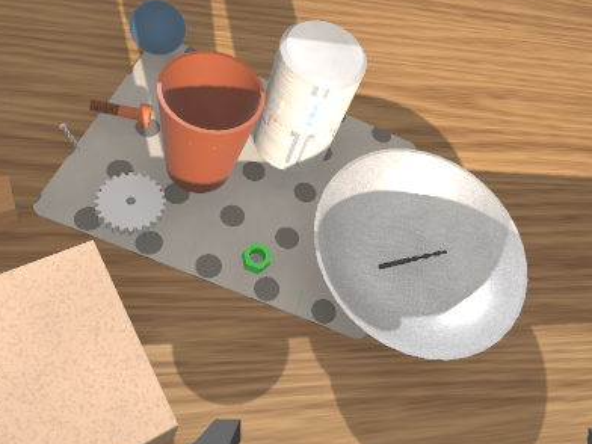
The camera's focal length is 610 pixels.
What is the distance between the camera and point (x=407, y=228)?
I'd estimate 52.3 centimeters.
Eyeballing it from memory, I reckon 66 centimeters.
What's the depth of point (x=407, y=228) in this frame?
I'd say 52.3 centimeters.
